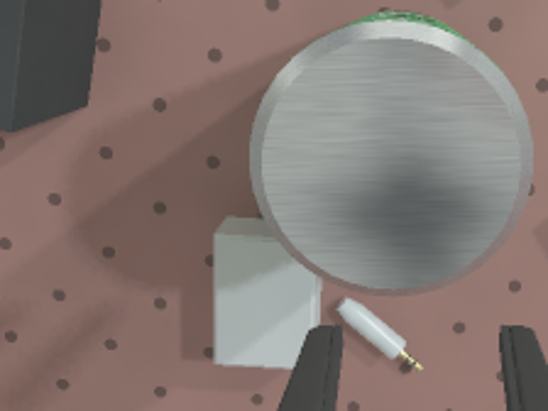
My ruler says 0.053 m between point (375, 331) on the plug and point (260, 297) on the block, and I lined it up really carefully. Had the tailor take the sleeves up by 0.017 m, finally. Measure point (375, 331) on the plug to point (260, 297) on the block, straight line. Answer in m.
0.053
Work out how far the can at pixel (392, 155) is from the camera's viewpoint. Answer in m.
0.171
